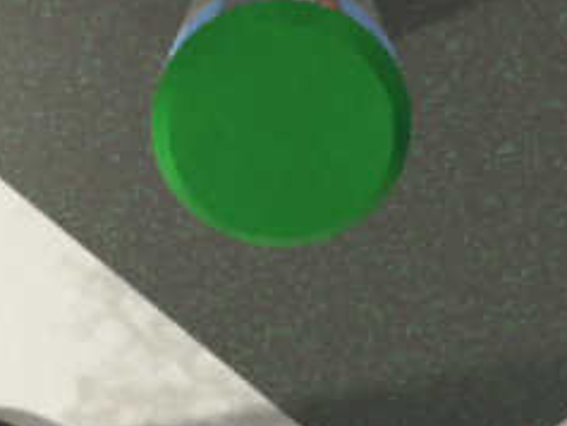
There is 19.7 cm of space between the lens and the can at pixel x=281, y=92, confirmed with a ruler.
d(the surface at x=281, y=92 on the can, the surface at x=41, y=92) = 16.6 cm
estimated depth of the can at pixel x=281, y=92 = 19.7 cm
